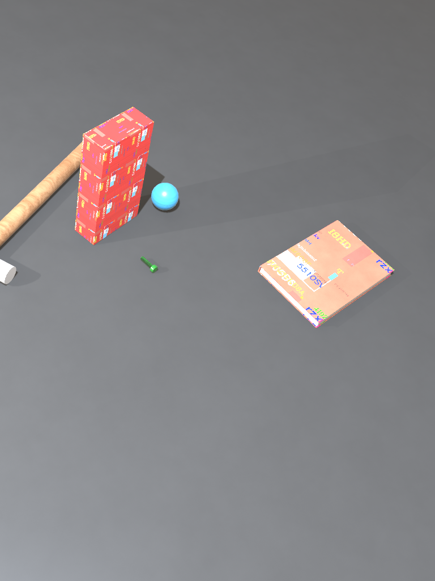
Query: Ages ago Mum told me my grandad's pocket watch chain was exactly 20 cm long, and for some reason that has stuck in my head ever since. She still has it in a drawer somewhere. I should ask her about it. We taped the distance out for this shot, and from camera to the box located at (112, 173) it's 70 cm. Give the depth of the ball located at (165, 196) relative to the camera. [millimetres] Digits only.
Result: 794
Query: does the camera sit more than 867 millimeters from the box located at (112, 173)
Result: no
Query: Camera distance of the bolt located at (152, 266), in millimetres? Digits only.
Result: 752
